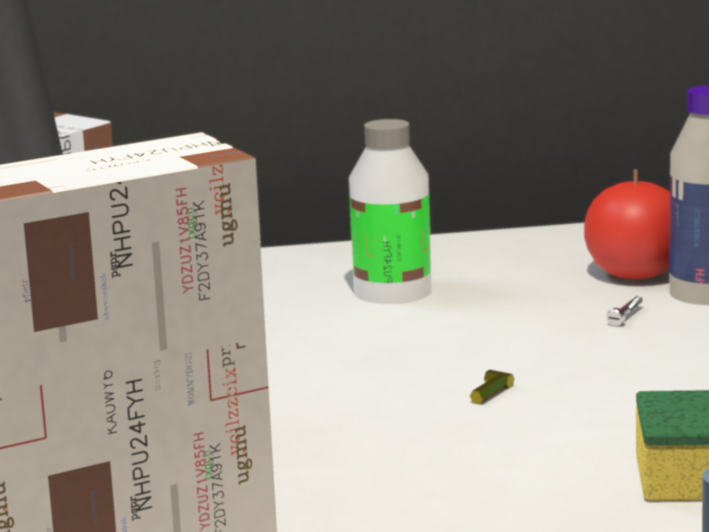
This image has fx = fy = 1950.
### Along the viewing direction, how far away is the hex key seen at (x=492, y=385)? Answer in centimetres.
114.1 centimeters

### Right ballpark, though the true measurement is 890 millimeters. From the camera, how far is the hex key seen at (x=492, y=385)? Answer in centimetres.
89 centimeters

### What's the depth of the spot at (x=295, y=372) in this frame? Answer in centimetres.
93.4 centimeters

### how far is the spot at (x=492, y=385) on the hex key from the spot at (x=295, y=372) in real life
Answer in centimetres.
10.2 centimeters

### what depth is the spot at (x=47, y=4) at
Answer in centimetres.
116.2 centimeters

